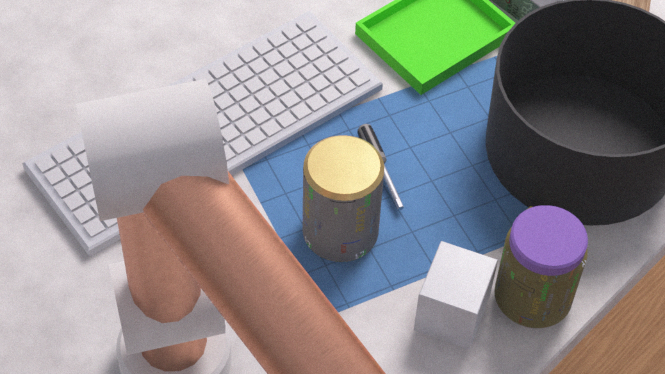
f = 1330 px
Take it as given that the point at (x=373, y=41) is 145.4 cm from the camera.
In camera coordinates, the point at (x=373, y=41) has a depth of 145.4 cm.
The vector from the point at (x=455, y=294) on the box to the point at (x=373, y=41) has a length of 36.1 cm.
